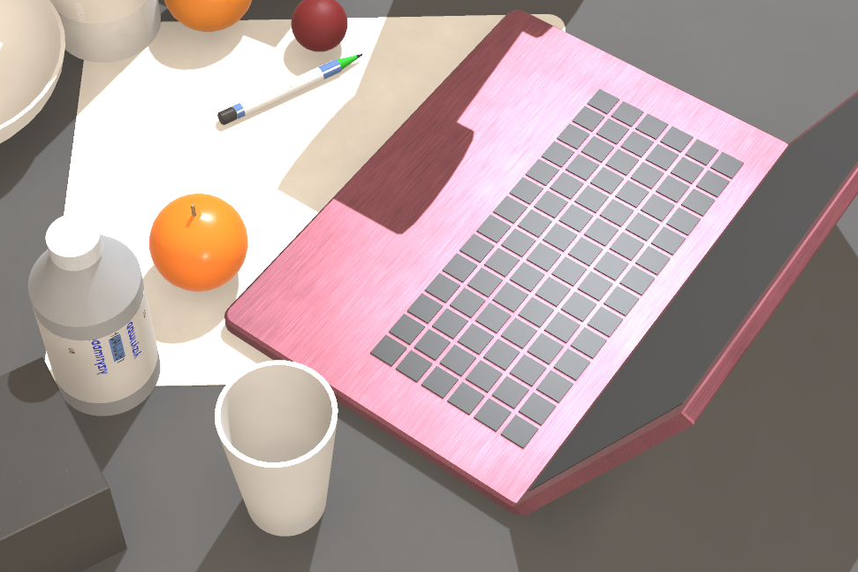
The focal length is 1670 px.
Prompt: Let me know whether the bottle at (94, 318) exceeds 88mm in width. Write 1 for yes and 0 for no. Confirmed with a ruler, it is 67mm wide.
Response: 0

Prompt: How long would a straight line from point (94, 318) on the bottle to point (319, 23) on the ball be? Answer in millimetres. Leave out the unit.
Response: 343

